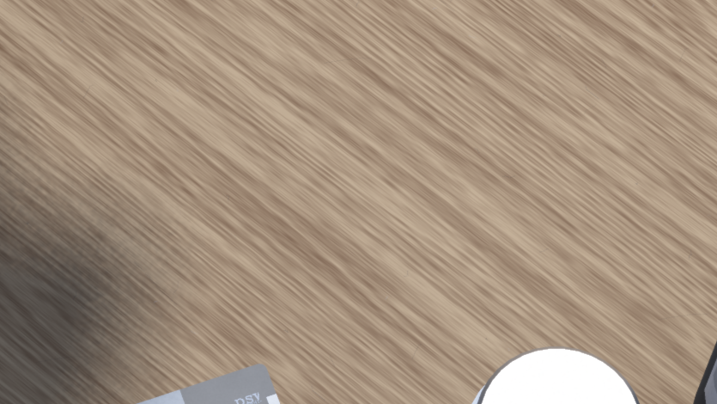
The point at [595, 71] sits 1.33 m from the camera.
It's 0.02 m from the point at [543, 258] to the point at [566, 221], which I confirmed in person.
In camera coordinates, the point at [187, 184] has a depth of 1.26 m.
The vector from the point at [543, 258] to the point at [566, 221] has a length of 0.02 m.
